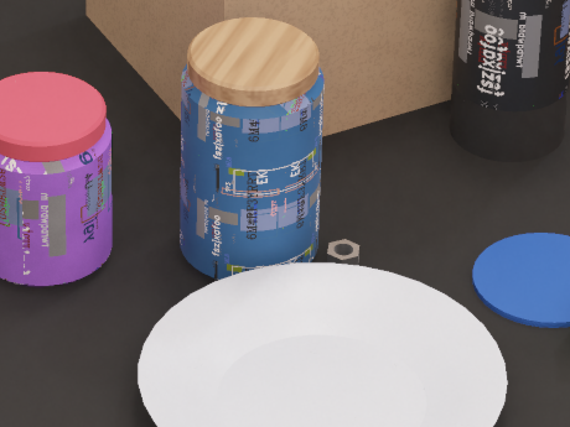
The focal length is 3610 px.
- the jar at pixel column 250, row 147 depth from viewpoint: 216 centimeters.
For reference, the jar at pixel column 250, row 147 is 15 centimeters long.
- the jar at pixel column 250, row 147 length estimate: 15 centimeters.
